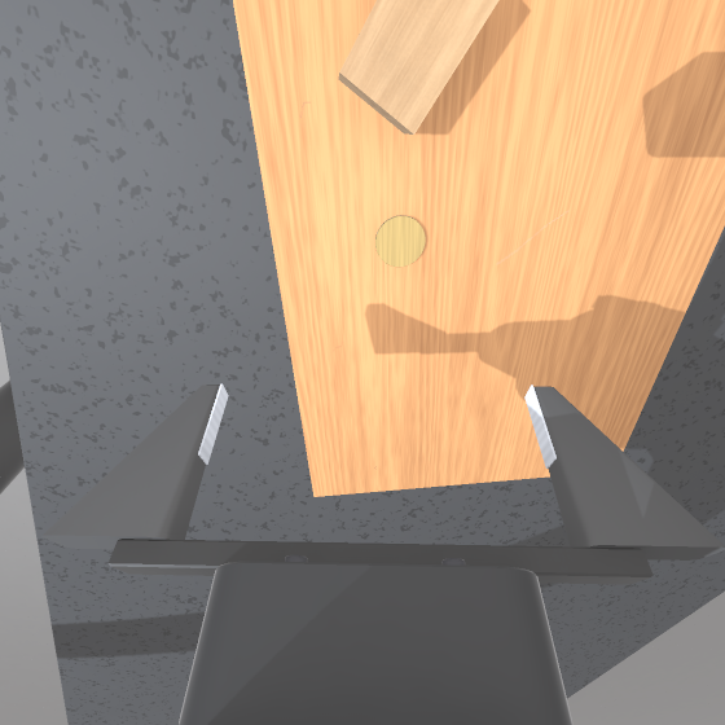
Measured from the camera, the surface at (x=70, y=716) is 43 cm away.
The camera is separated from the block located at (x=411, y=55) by 12 cm.
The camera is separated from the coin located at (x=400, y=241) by 17 cm.
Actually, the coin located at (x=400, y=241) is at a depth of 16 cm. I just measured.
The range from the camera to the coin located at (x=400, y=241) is 16 cm.
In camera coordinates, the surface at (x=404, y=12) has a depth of 11 cm.
